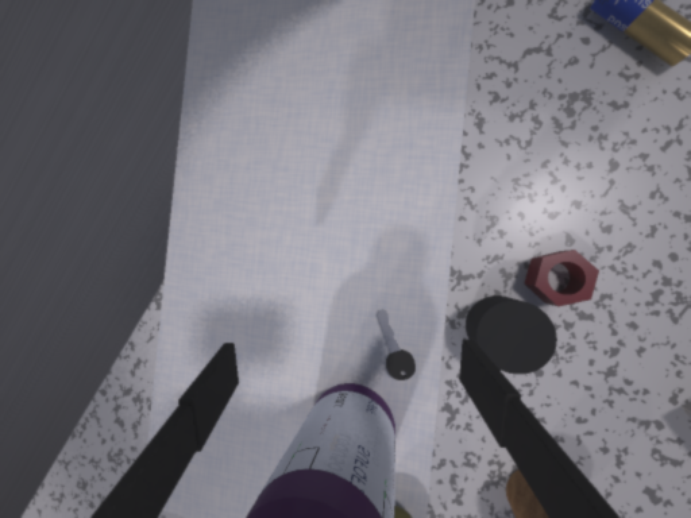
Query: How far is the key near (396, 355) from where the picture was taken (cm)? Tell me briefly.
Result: Roughly 20.8cm.
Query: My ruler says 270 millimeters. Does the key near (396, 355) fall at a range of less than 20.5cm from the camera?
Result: no
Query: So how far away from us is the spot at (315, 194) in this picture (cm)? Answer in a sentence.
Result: The camera is 29.4cm from the spot at (315, 194).
